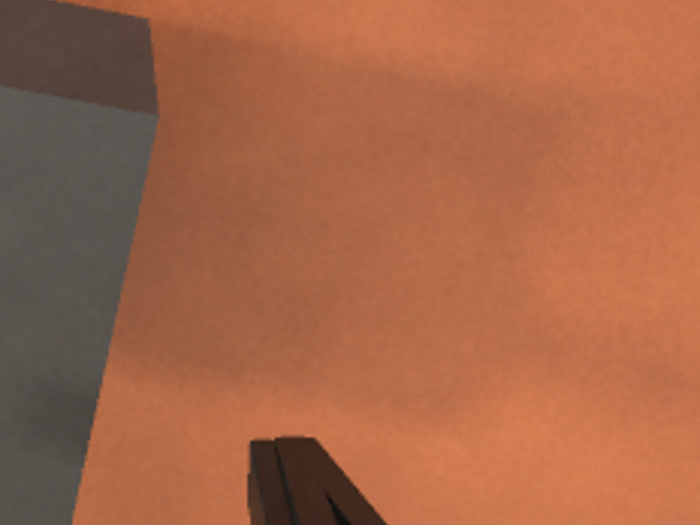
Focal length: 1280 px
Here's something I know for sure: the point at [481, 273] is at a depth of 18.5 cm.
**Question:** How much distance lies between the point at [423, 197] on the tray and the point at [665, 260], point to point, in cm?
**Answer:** 3.5 cm

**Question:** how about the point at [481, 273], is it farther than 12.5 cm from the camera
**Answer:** yes

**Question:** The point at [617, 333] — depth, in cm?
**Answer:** 19.2 cm

